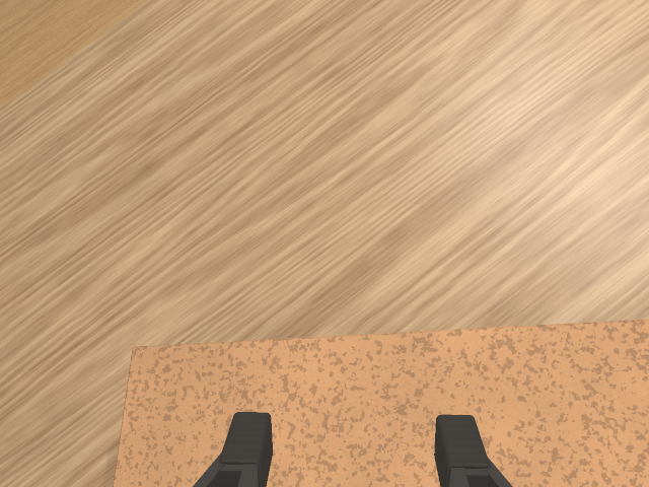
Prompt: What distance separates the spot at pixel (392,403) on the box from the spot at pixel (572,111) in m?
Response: Roughly 0.17m.

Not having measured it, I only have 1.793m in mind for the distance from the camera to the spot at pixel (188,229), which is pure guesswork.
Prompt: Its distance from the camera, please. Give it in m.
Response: Estimated at 0.309m.

